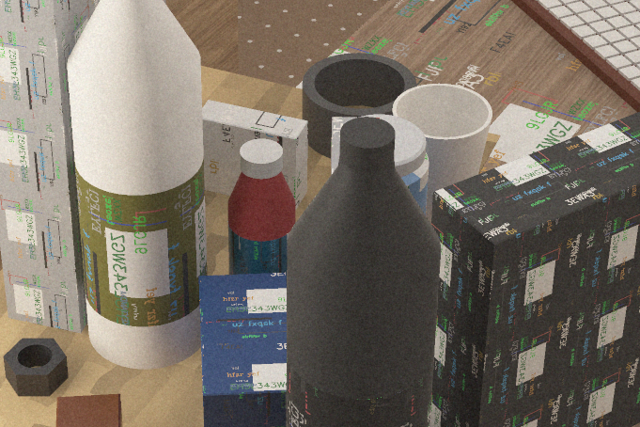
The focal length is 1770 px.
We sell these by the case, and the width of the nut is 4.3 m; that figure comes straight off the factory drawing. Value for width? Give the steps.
4.3 m can't be right, so I'll go by the picture.
Distance ~ 123.7 cm
Opposite edges: (5, 366), (67, 366)
Size in the image = 67 - 5 = 62 px
Real size = distance * size in the image / focal length = 123.7 * 62 / 1770 = 4.3 cm
